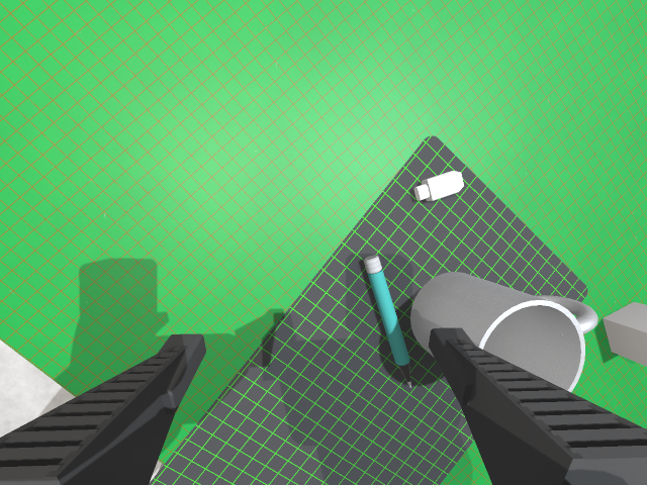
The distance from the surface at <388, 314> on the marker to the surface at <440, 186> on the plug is 104mm.
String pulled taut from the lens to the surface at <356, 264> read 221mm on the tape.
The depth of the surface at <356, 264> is 221mm.
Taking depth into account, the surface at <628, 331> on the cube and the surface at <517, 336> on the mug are 124mm apart.
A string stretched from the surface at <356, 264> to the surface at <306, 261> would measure 38mm.
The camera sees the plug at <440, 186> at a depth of 214mm.
